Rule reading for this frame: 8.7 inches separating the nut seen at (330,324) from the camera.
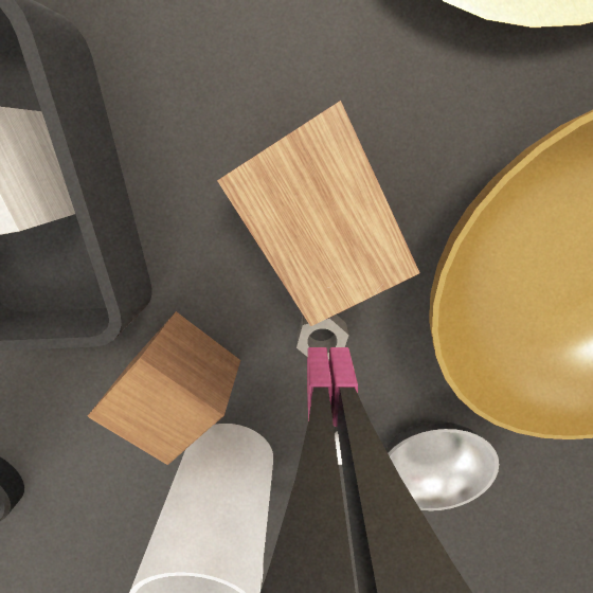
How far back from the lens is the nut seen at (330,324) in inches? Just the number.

8.7

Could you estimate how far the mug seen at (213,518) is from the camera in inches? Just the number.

8.3

